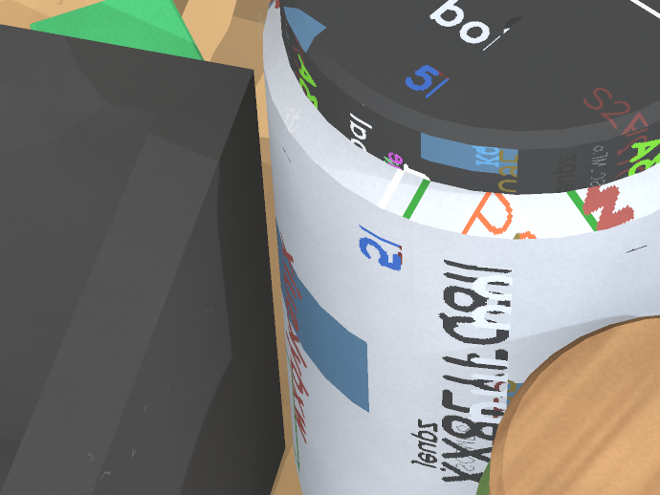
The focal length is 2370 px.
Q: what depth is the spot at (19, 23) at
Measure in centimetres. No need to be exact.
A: 58 centimetres
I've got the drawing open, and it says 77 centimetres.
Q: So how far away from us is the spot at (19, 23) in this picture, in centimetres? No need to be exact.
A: 77 centimetres
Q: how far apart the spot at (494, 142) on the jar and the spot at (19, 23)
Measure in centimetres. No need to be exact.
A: 32 centimetres
